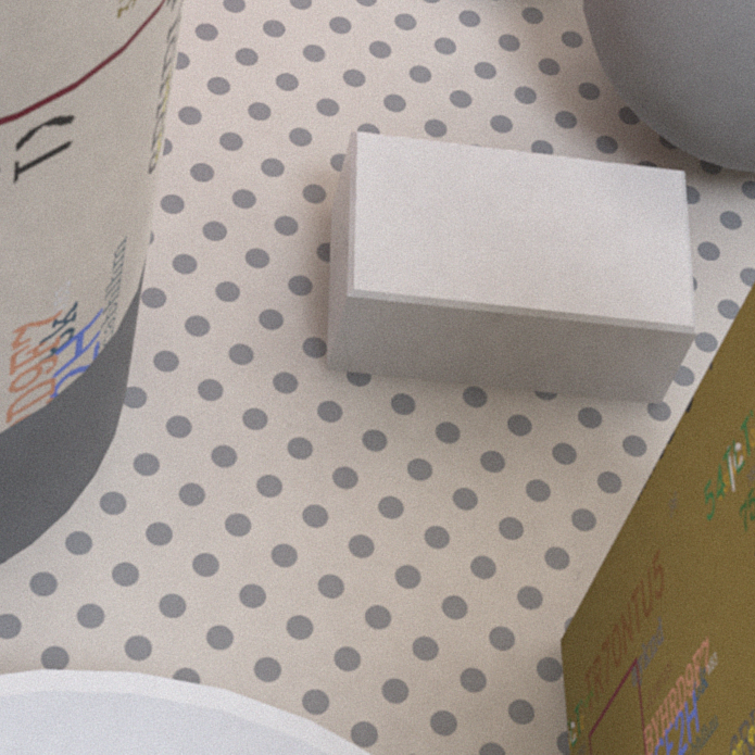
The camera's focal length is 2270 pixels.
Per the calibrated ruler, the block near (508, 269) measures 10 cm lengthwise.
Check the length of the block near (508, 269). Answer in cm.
10
